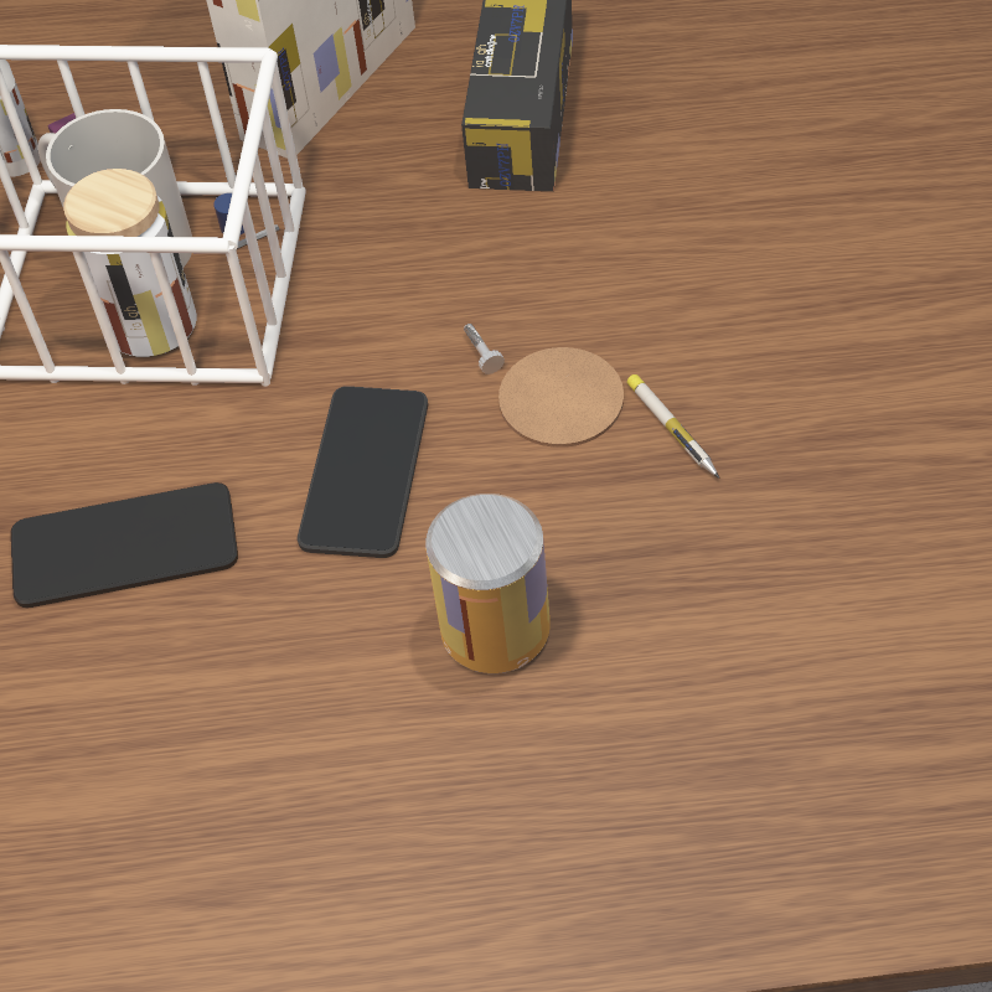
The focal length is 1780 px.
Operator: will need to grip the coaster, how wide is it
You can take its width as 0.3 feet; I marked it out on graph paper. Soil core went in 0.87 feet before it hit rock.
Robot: Based on your figure, 0.3 feet.
